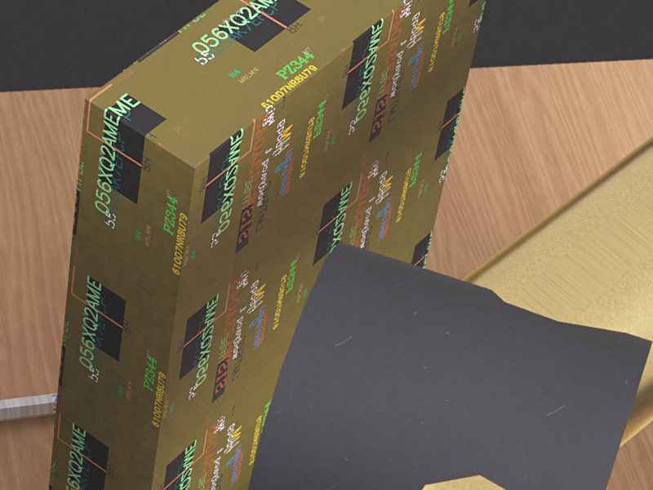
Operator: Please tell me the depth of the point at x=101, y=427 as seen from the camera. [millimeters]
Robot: Approximately 1110 mm.
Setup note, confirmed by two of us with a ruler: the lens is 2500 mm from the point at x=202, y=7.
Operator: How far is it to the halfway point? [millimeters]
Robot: That comes to 1250 mm.
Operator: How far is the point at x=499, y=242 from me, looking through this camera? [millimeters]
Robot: 1383 mm.
